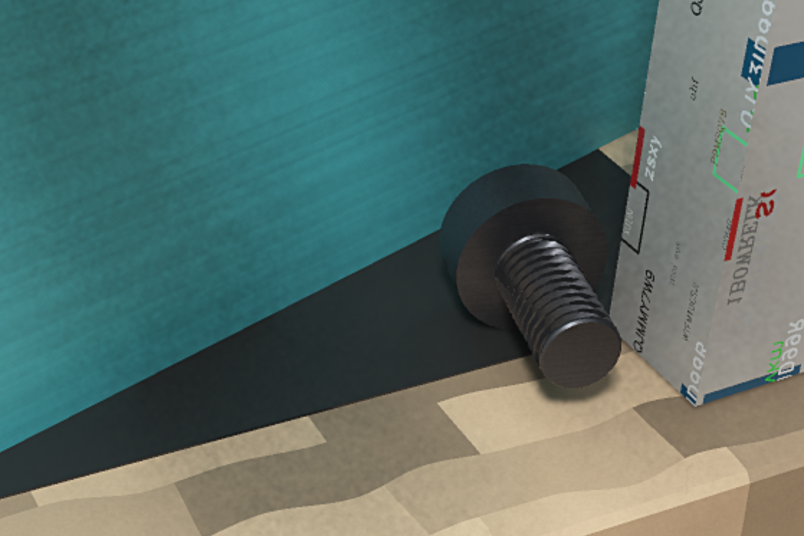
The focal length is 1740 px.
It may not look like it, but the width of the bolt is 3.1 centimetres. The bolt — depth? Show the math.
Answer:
True size ~ 3.1 cm (your figure)
Edges: (471, 312), (606, 245)
Size in pixels = sqrt((606 - 471)**2 + (312 - 245)**2) = 151 px
Distance = focal length * true size / size in pixels = 1740 * 3.1 / 151 = 35.7 cm
